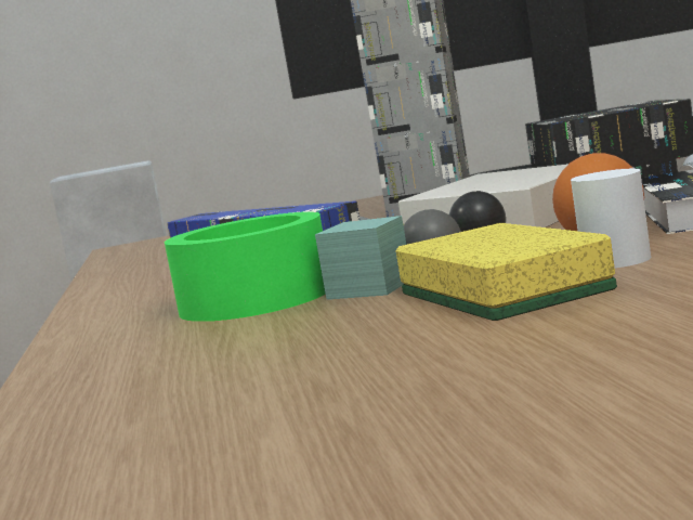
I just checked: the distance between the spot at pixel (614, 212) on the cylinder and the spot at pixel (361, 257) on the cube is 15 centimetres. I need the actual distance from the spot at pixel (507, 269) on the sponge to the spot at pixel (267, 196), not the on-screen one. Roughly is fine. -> 344 centimetres.
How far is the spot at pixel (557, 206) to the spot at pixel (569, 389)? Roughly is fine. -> 29 centimetres.
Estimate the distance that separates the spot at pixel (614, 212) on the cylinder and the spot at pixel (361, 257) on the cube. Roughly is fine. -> 15 centimetres.
